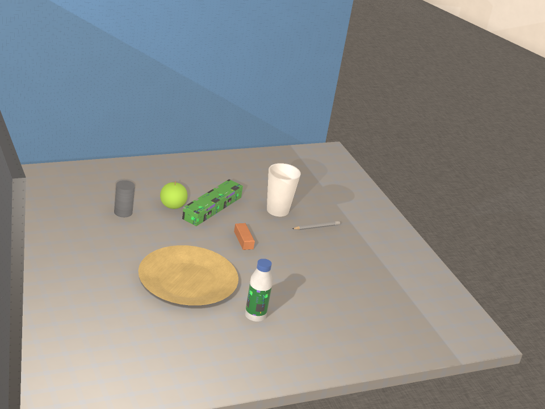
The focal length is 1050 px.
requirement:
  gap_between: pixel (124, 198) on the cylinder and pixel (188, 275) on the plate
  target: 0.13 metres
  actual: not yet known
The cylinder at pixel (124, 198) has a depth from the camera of 2.47 metres.
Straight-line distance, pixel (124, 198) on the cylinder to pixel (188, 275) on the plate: 0.27 metres.
